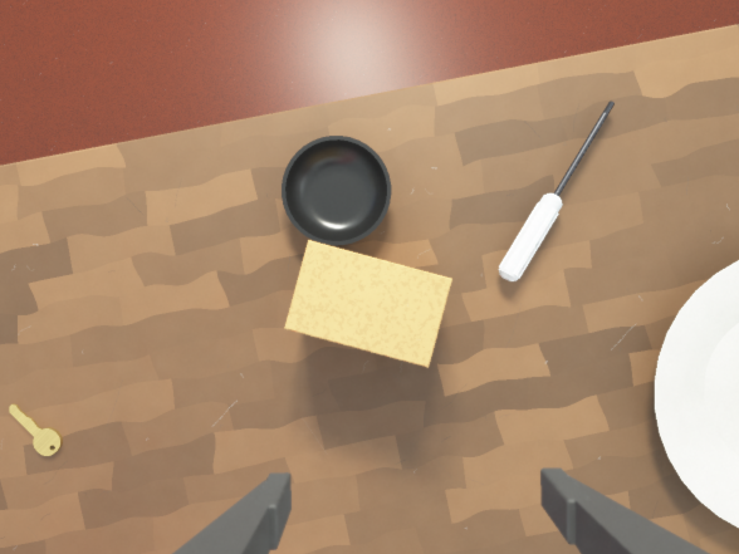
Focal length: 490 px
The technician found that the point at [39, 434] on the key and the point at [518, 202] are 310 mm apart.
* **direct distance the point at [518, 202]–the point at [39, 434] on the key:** 310 mm
